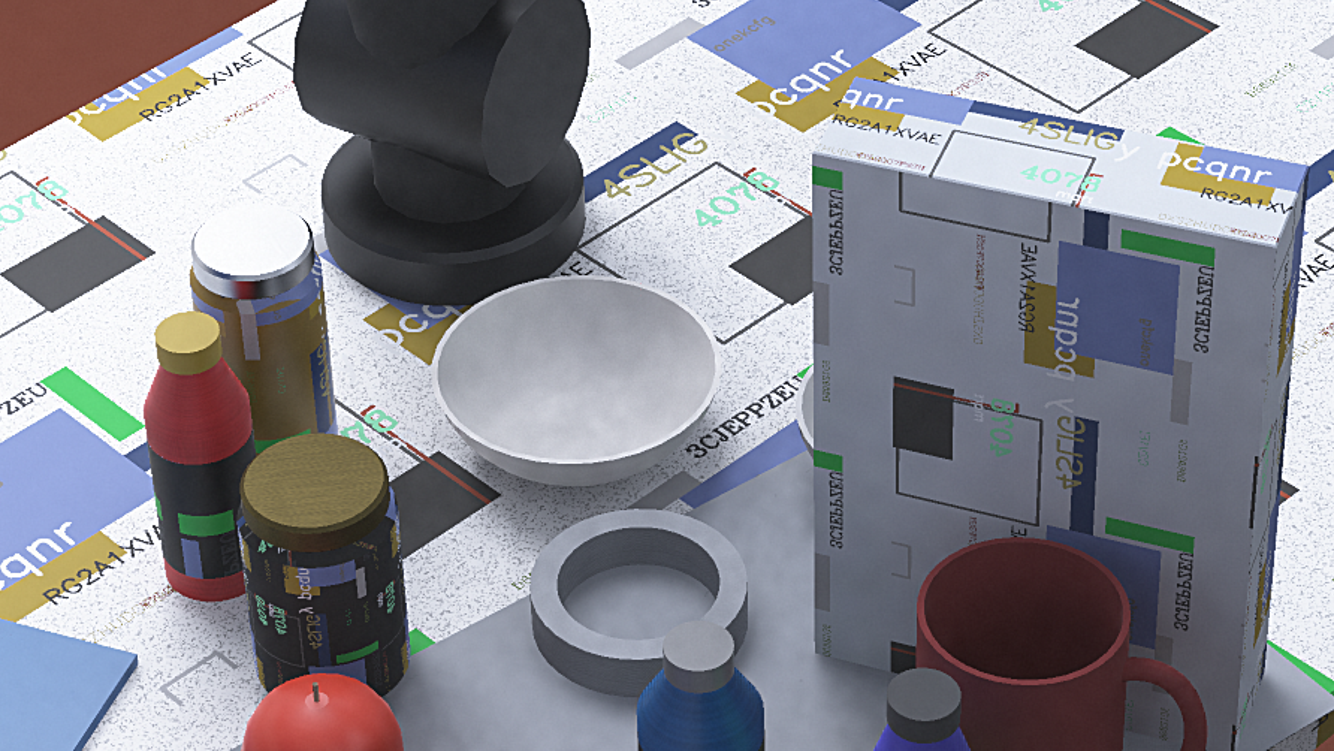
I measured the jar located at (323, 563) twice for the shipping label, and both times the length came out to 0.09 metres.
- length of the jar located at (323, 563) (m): 0.09
